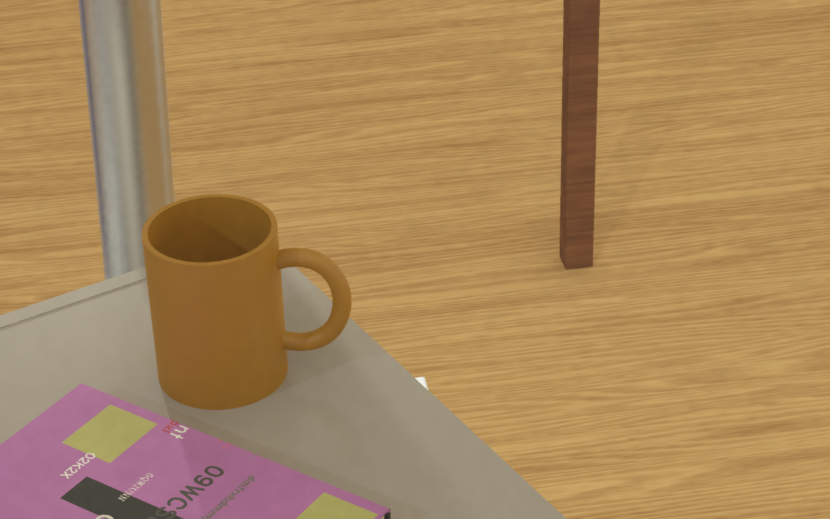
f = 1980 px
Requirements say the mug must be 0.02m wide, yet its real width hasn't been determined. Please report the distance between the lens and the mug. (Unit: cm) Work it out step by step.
Physical size ≈ 10.2 cm
Opposite edges: (150, 309), (349, 286)
Apparent size = √((349 - 150)² + (309 - 286)²) = 200 px
Depth = focal length · physical size / apparent size = 1980 · 10.2 / 200 = 101.0 cm
